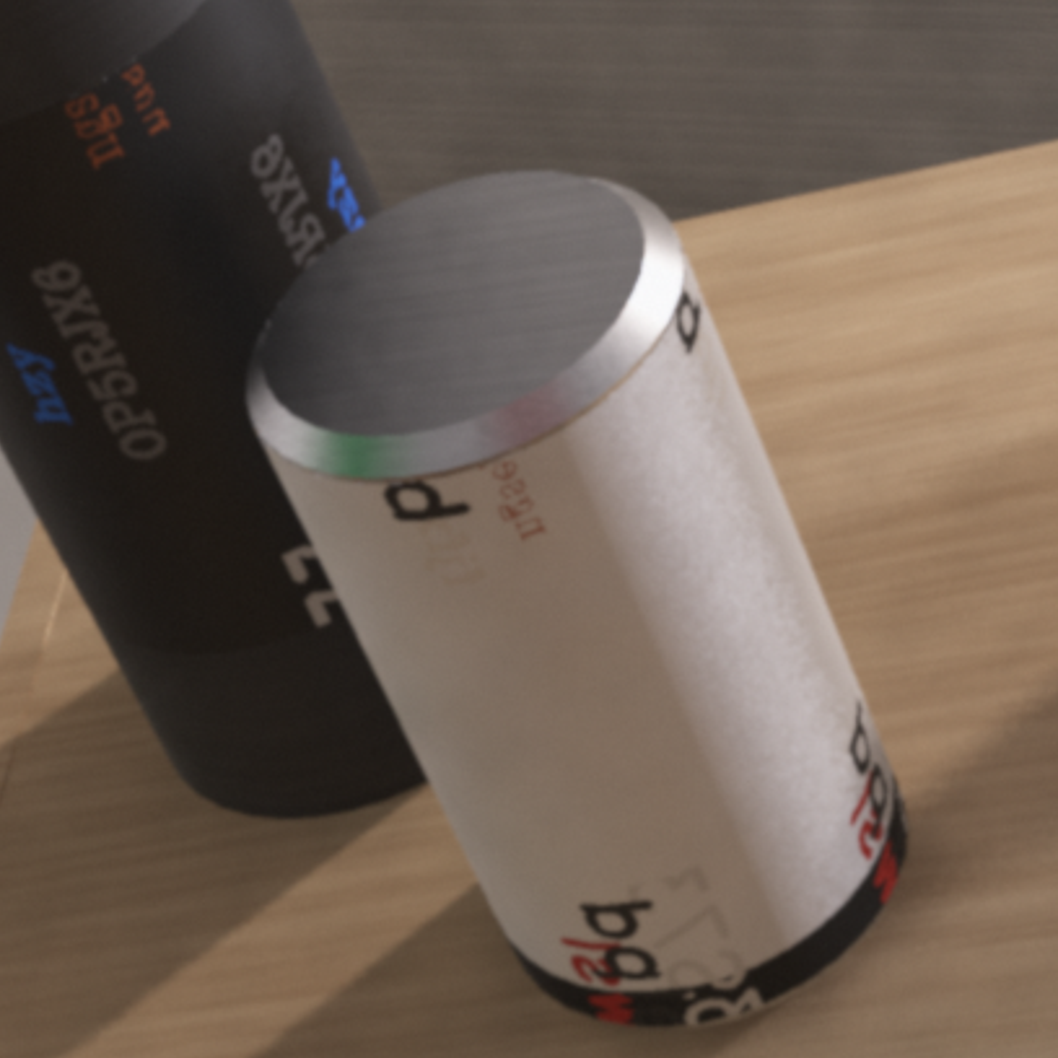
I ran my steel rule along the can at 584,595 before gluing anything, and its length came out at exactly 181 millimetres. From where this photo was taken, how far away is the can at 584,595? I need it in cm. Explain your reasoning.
True span ≈ 18.1 cm (given)
Edge pixels: (404, 204), (788, 995)
Span in pixels = √((788 - 404)² + (995 - 204)²) = 879 px
Focal length ≈ 3680 px
Depth = focal length × true span / span in pixels = 3680 × 18.1 / 879 = 75.8 cm
